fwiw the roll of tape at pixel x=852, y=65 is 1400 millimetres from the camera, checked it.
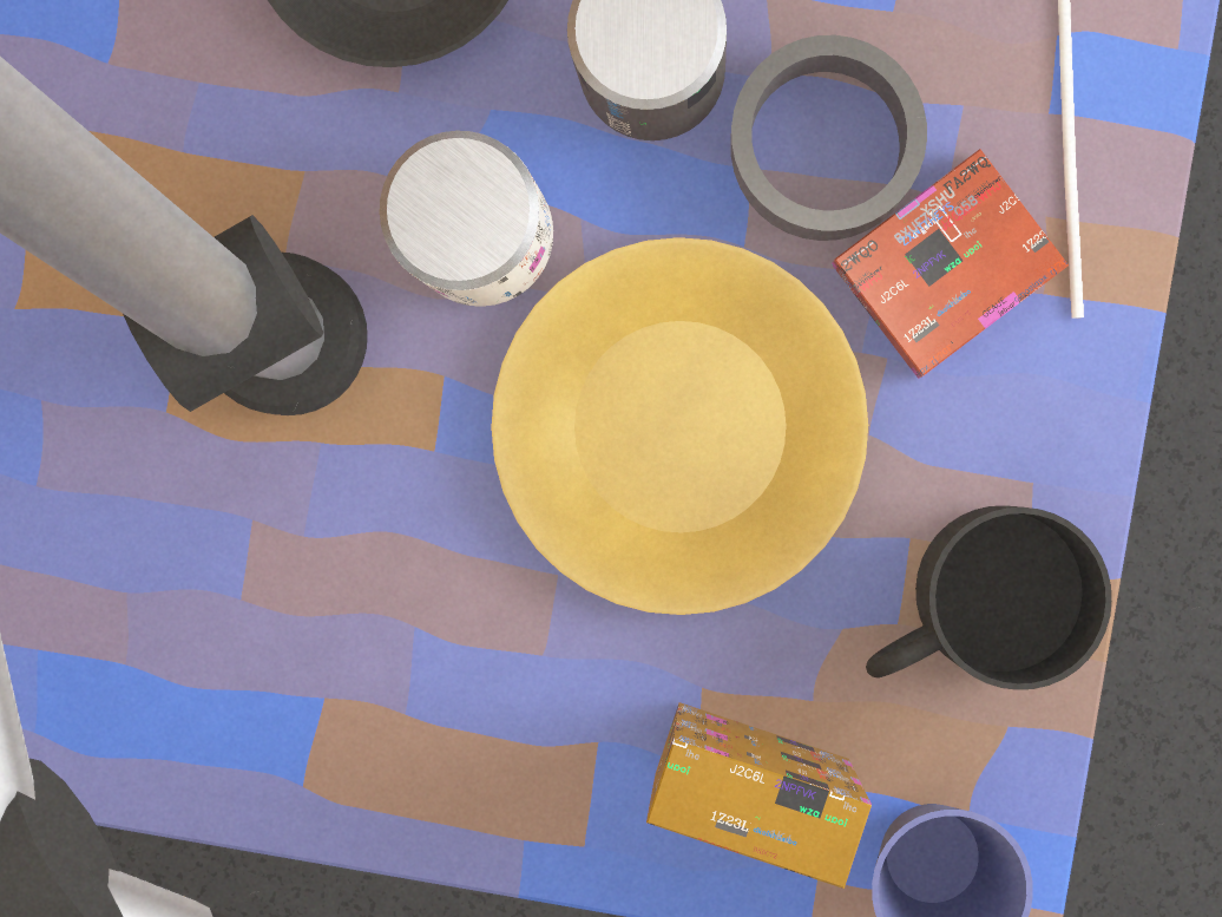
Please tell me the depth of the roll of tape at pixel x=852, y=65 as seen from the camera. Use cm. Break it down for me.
Distance: about 140.0 cm (given)
So the depth is 140.0 cm.
